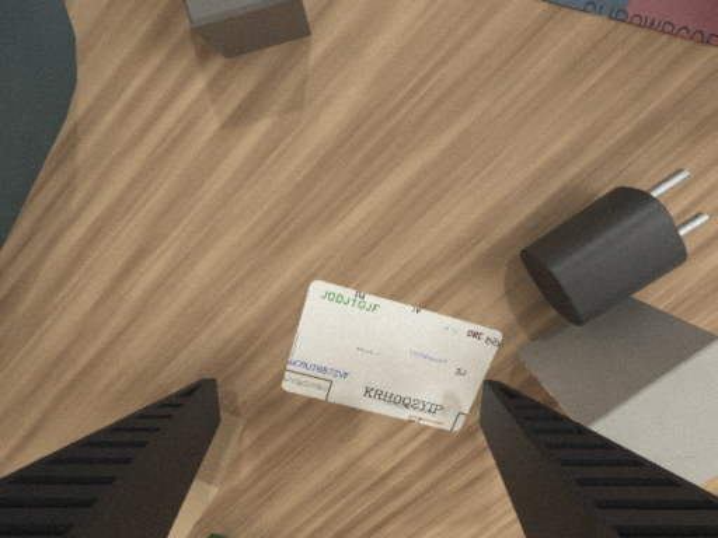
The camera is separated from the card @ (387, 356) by 15.3 cm.
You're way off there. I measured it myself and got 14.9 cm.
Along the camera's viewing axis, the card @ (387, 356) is 14.9 cm out.
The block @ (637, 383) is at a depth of 10.7 cm.
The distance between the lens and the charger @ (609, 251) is 11.3 cm.
